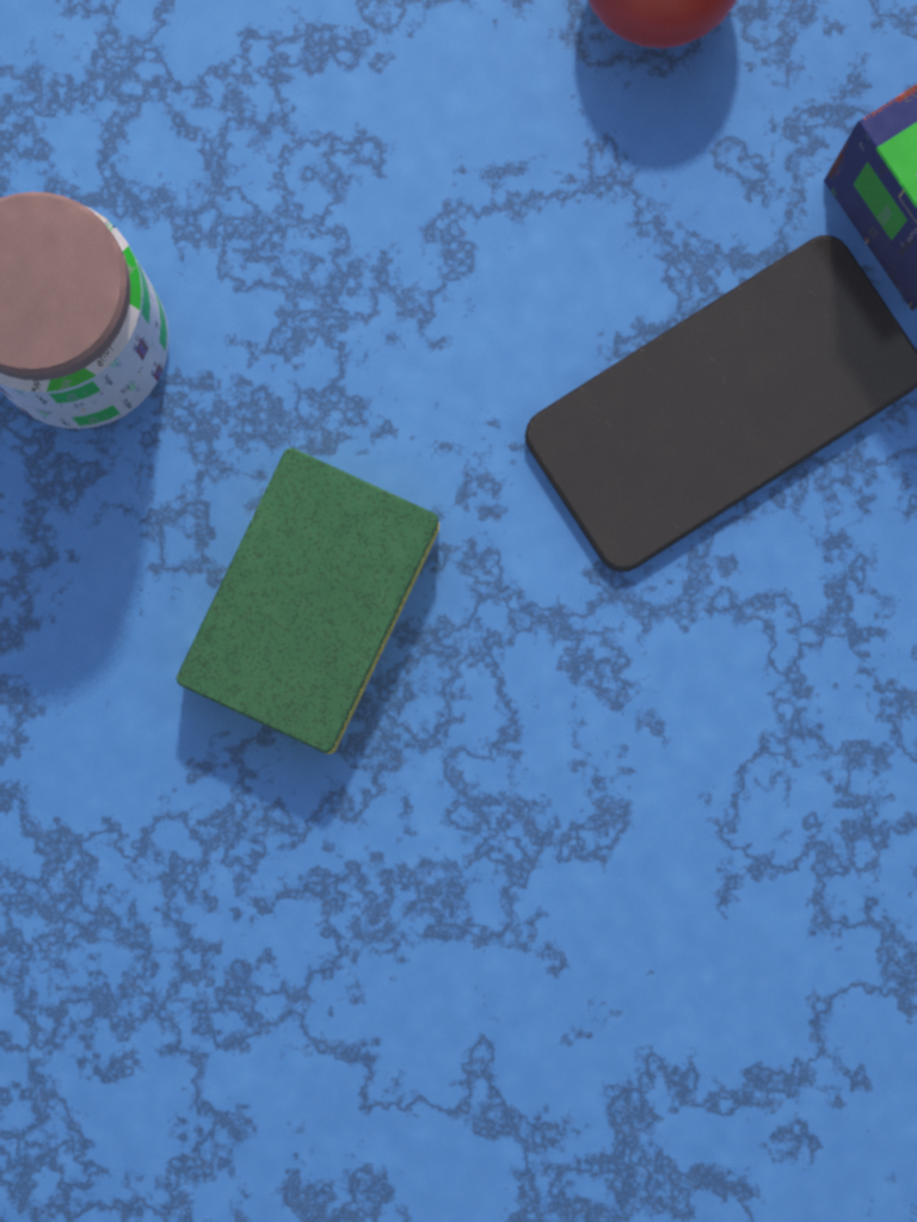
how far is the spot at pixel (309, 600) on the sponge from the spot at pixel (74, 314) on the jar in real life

It comes to 154 mm.

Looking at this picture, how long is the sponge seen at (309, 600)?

About 108 mm.

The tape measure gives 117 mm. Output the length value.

117 mm.

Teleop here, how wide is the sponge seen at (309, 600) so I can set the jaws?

78 mm wide.

